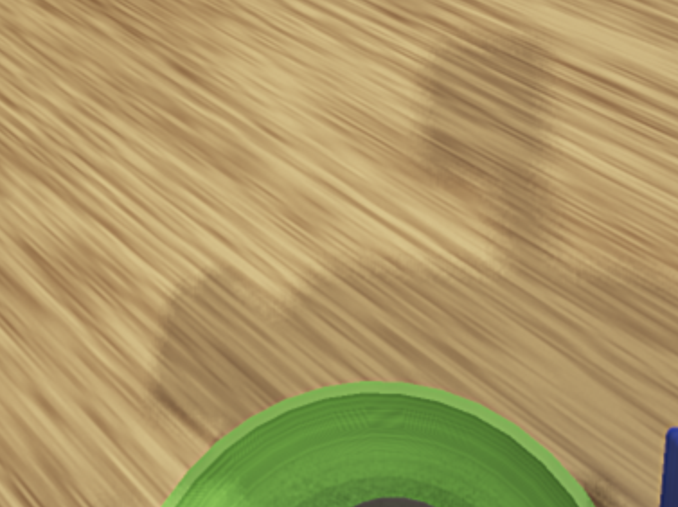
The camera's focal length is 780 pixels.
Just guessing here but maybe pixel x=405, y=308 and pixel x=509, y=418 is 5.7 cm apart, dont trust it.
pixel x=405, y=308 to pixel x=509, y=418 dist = 4.5 cm
